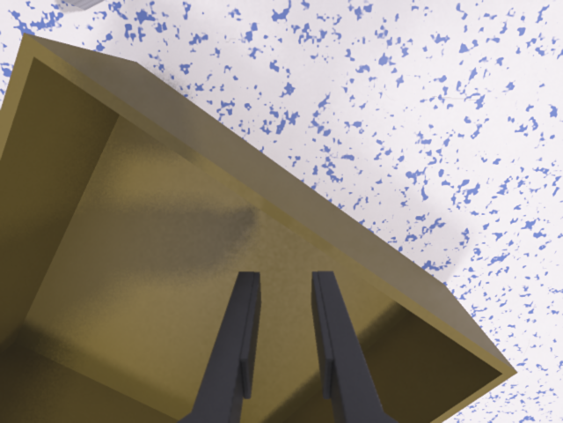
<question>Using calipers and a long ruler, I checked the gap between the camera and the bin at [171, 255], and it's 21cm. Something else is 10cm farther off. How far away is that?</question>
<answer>31cm</answer>
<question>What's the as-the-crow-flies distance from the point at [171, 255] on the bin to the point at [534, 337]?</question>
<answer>30cm</answer>
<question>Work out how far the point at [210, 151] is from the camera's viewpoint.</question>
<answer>12cm</answer>
